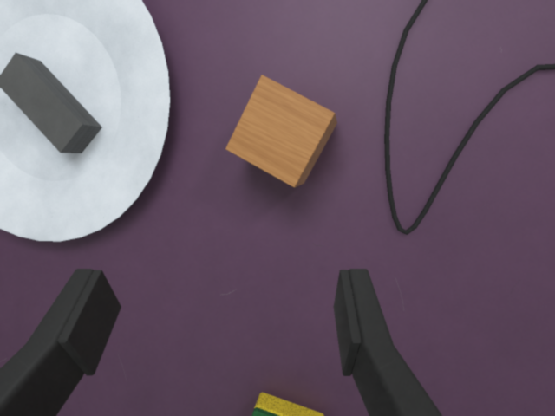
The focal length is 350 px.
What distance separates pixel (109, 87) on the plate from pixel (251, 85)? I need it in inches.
About 4.9 inches
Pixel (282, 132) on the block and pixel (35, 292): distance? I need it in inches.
About 11.9 inches
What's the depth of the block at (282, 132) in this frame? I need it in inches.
About 8.8 inches
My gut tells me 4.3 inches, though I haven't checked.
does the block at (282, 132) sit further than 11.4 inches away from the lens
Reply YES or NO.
NO
